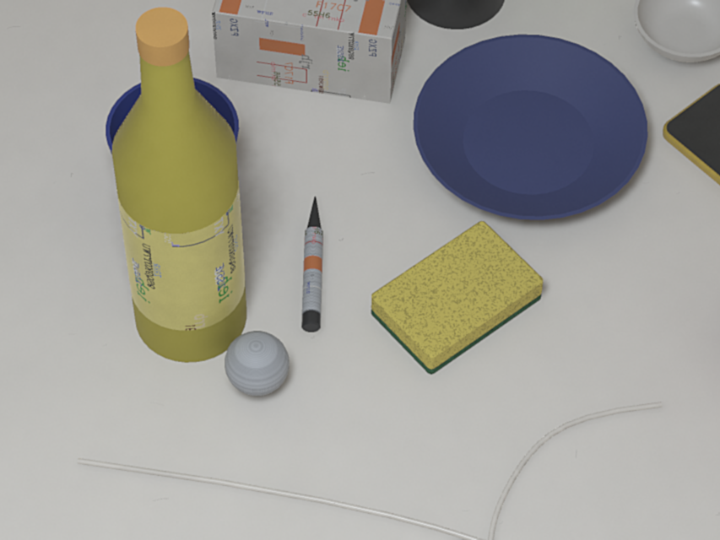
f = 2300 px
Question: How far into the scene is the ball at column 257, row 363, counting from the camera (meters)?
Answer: 1.49 m

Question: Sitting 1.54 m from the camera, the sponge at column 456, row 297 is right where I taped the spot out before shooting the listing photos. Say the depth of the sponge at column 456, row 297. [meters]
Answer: 1.54 m

